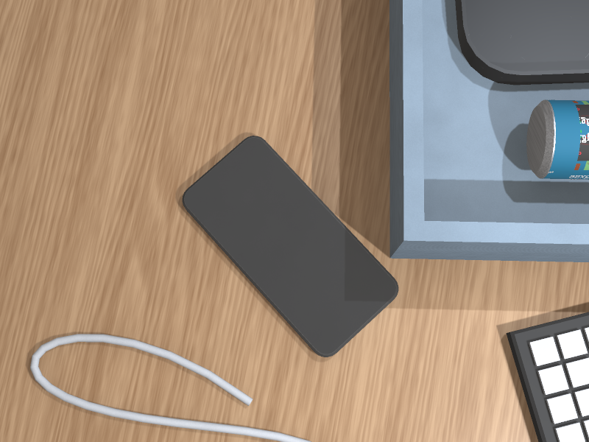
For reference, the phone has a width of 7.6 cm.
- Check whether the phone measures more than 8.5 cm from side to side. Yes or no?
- No
